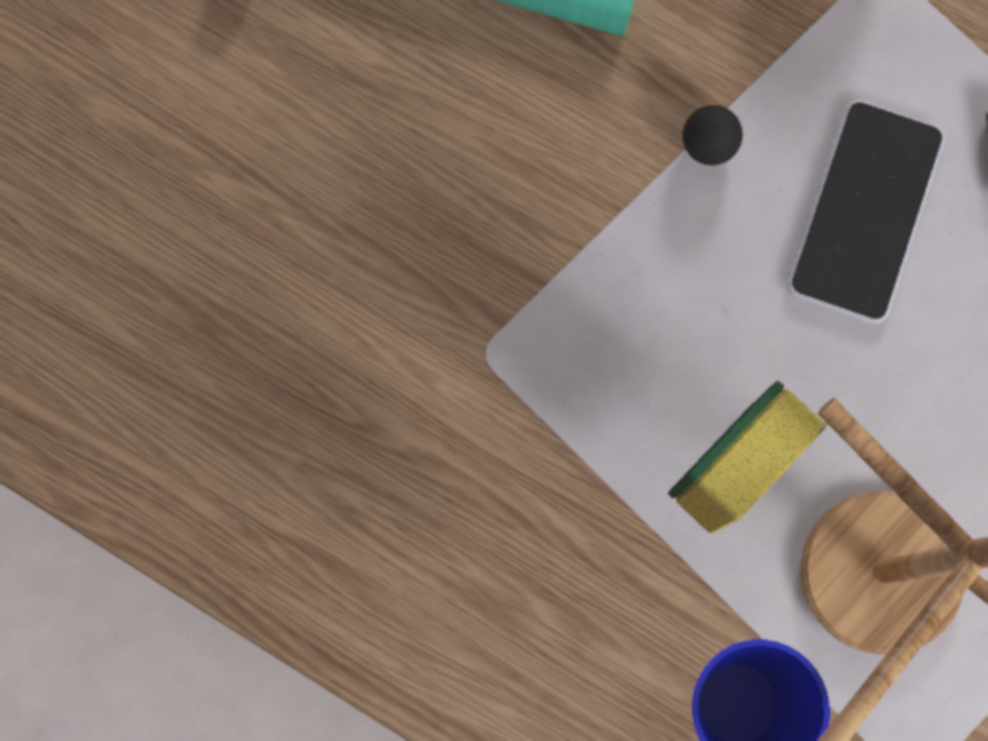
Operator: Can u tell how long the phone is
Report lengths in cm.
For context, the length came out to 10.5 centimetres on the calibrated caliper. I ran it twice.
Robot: 10.5 centimetres
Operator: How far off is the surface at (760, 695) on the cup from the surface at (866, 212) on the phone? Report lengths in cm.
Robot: 26.7 centimetres
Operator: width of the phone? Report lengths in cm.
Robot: 5 centimetres
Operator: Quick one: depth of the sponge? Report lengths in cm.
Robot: 63.8 centimetres
